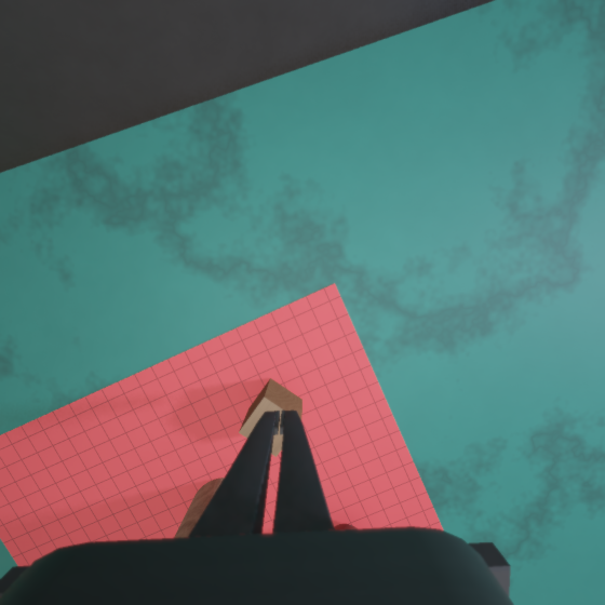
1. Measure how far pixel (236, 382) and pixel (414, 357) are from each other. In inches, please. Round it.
5 in
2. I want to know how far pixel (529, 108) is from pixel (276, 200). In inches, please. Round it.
7 in
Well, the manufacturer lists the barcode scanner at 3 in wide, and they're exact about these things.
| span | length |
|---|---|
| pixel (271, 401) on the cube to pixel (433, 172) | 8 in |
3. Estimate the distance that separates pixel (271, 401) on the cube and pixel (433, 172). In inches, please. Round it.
8 in
